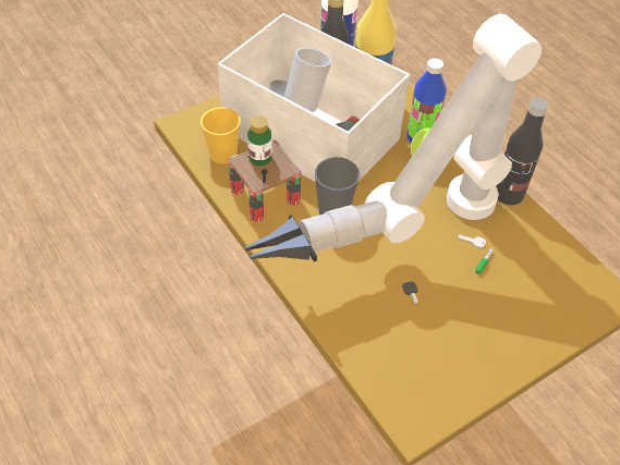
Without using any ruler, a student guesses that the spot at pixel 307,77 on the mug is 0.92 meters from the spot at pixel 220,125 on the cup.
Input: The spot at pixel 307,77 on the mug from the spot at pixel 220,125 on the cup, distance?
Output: That's roughly 0.21 meters.
